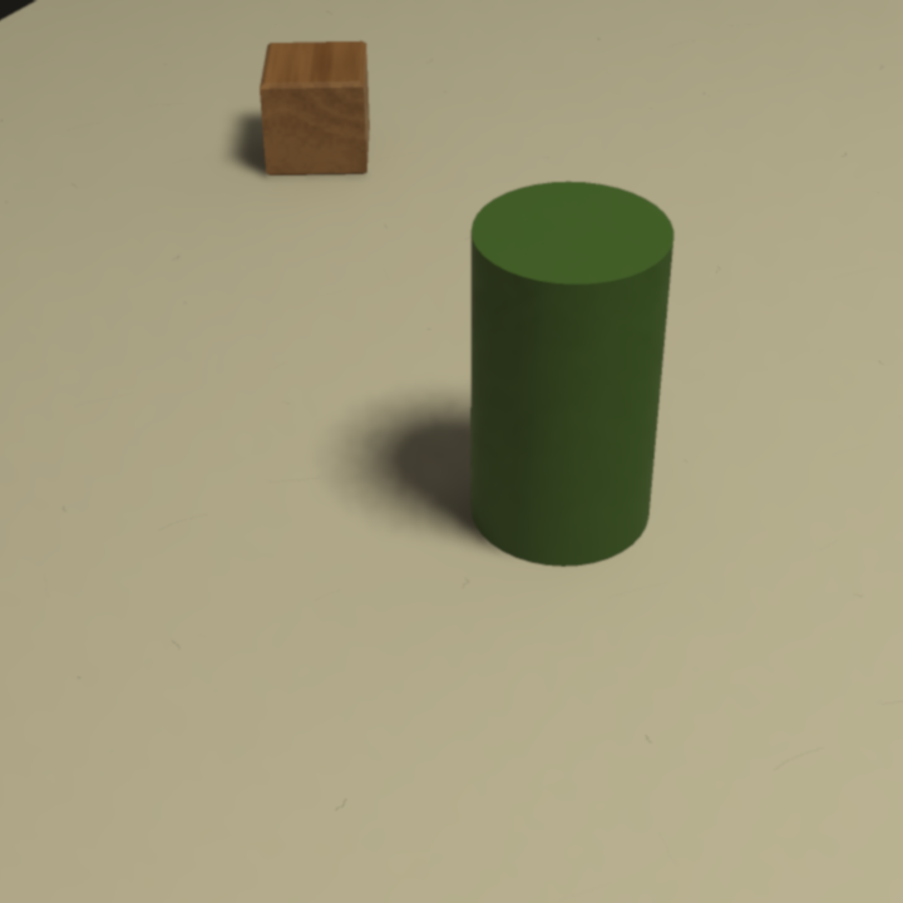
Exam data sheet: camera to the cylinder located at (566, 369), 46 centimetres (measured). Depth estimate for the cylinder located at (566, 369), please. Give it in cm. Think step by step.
Distance = 46.0 cm (your figure)
No estimate is needed, so the answer is 46.0 cm.
